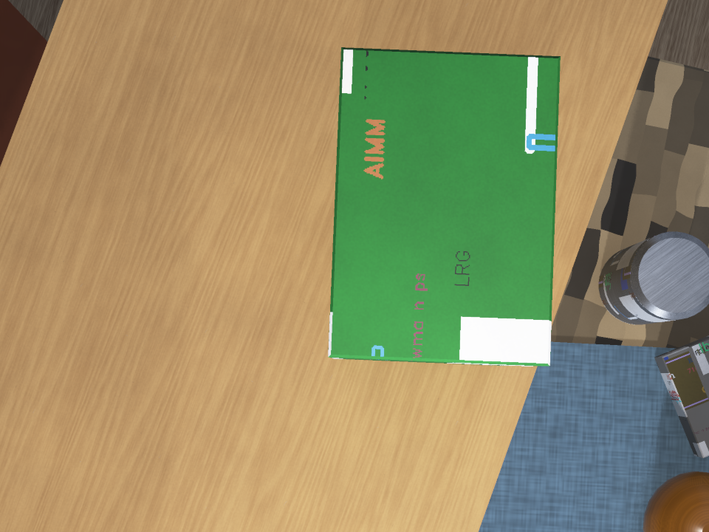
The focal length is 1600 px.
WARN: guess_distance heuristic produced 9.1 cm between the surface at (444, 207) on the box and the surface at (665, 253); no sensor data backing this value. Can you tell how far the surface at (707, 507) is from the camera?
about 101.8 cm
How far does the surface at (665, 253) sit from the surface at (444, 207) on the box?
about 51.5 cm
